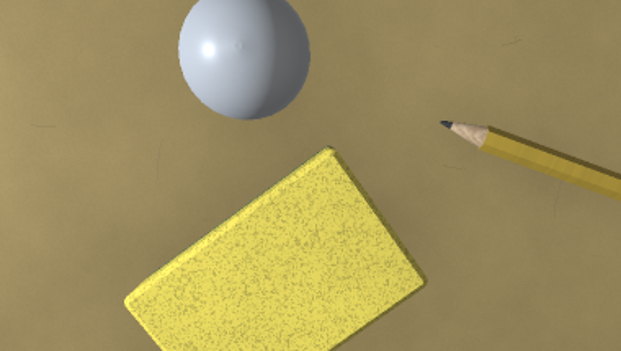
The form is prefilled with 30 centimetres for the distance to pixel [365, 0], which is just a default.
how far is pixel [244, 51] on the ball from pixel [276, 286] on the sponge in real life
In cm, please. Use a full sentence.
The Euclidean distance from pixel [276, 286] on the sponge to pixel [244, 51] on the ball measures 7.6 centimetres.
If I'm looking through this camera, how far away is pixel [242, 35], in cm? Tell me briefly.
The z-distance from the camera to pixel [242, 35] is 19.6 centimetres.
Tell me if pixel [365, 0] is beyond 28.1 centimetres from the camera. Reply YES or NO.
NO
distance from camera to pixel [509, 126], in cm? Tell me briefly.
The distance between the lens and pixel [509, 126] is 24.1 centimetres.
